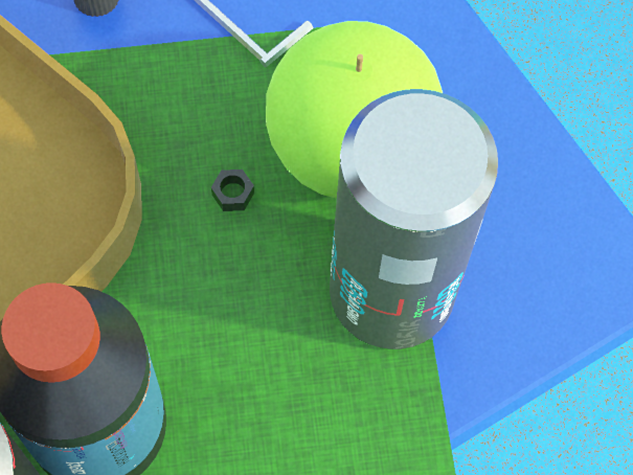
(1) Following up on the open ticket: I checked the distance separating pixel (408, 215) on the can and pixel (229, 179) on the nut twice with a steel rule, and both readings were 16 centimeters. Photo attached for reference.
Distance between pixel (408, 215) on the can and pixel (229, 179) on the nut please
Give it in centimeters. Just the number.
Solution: 16
